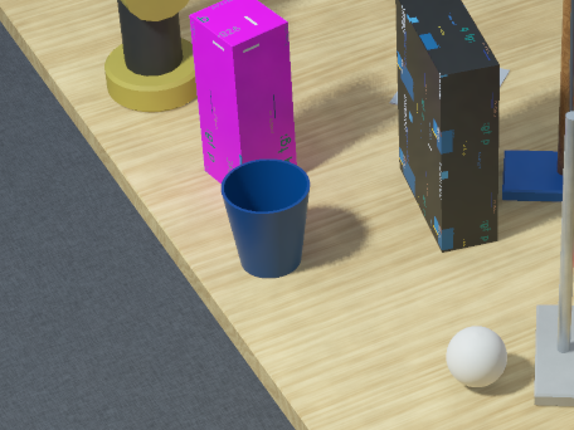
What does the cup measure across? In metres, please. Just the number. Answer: 0.07
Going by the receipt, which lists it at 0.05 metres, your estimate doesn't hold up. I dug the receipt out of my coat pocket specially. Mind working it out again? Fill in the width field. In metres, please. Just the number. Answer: 0.05
